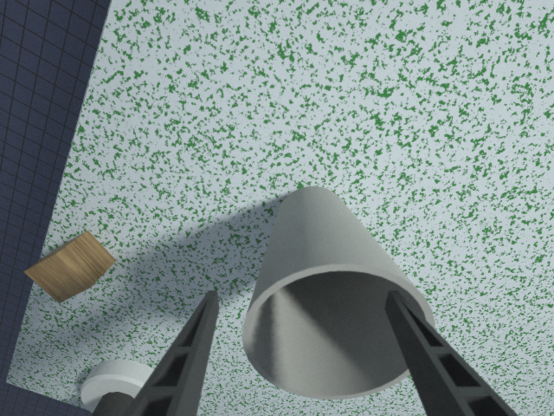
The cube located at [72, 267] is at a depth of 200 millimetres.
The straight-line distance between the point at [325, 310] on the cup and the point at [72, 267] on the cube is 188 millimetres.
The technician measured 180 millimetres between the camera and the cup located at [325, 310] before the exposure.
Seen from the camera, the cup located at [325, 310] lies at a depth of 180 millimetres.
